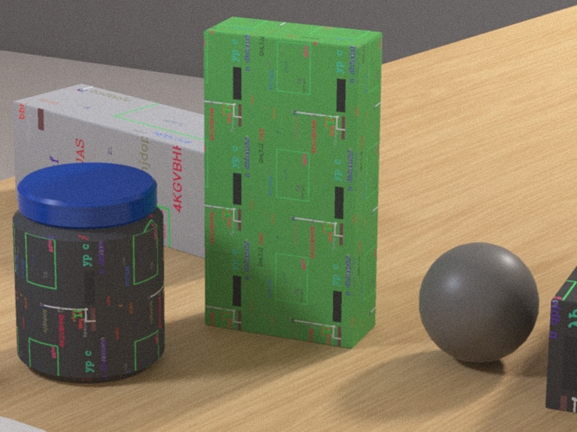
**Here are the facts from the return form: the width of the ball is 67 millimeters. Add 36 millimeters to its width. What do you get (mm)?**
103 millimeters

